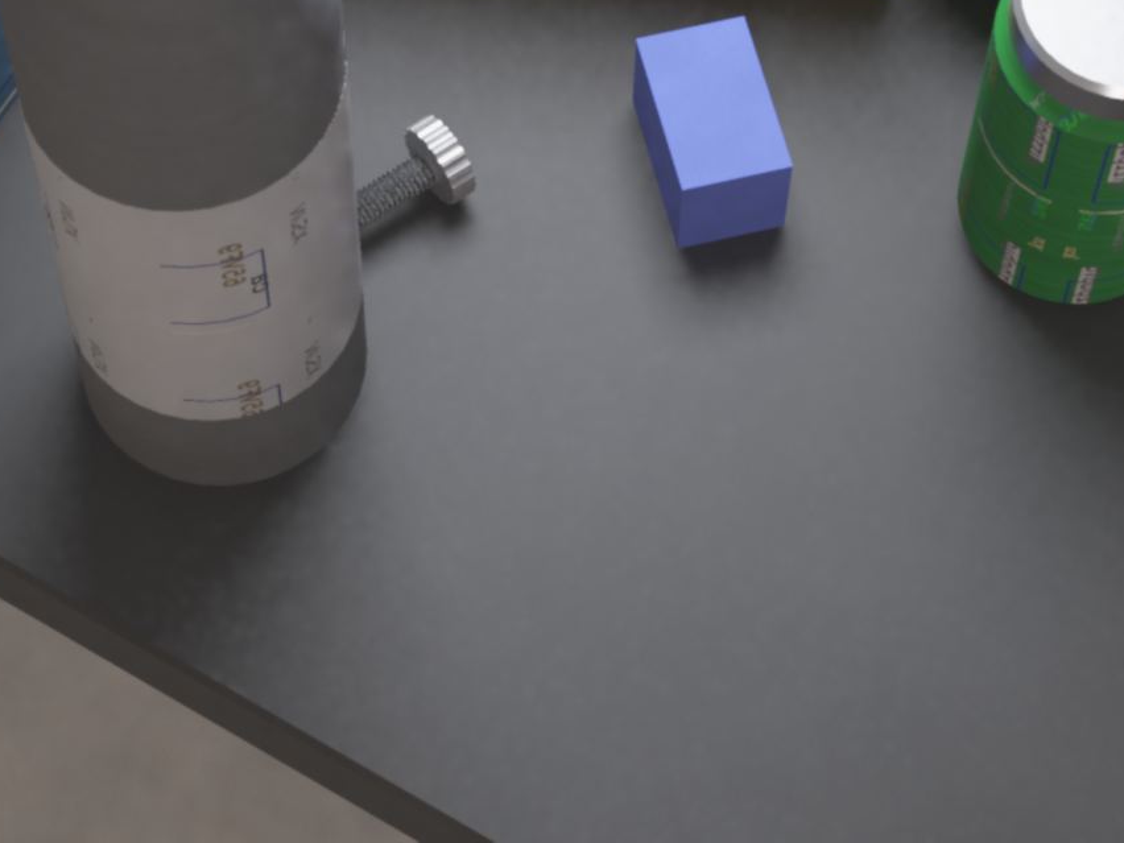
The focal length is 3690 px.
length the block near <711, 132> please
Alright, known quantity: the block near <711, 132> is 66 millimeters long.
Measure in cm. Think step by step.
Actual size: about 6.6 cm, as given
No estimate is needed, so the answer is 6.6 cm.
